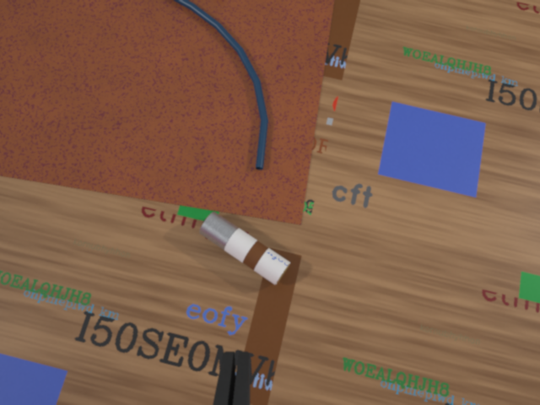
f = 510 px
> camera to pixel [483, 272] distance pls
About 28.2 centimetres.
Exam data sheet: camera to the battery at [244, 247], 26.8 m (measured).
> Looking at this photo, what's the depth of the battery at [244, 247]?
About 26.8 centimetres, going by the photo. Is 26.8 m a typo?
